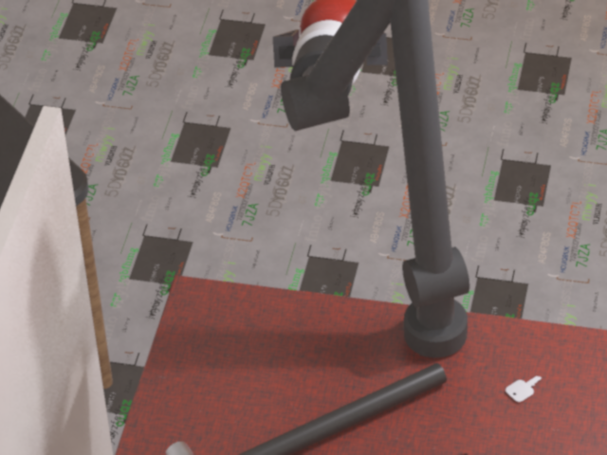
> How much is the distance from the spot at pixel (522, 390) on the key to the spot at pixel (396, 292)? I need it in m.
~1.37 meters
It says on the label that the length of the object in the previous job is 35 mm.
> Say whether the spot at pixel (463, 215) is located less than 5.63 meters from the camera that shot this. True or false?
True.
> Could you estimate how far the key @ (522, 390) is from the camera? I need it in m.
Maybe 2.61 meters.
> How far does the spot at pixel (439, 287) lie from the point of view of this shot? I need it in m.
Maybe 2.58 meters.
